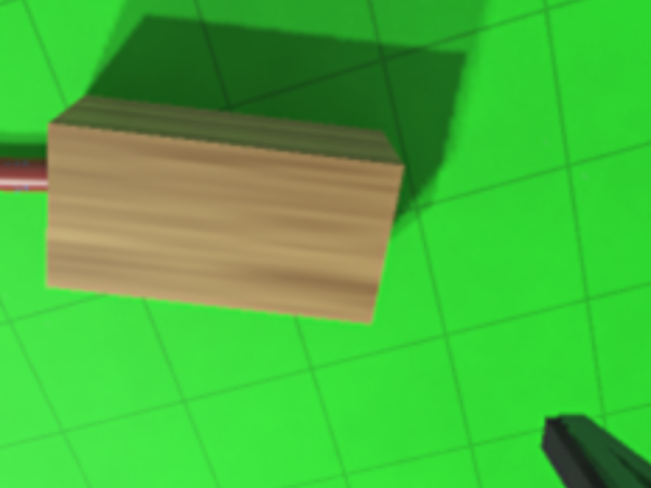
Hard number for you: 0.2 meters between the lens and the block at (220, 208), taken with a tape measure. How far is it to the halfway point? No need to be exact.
0.1 meters
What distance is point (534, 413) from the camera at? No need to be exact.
0.28 meters
